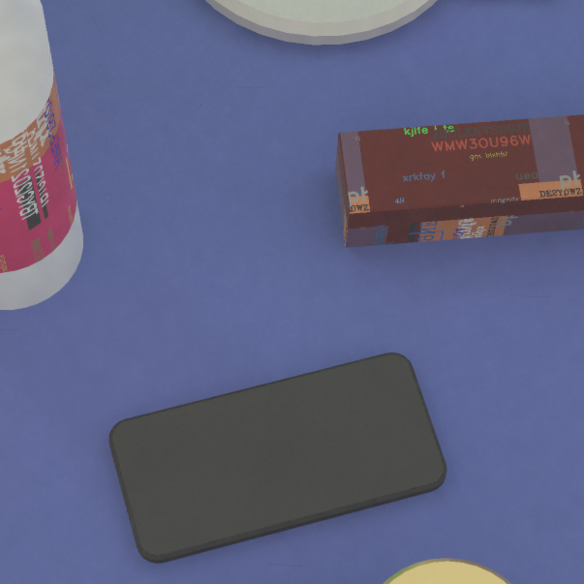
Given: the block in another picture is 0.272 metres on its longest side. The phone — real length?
I'd say 0.153 metres.

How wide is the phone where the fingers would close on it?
About 0.074 metres.

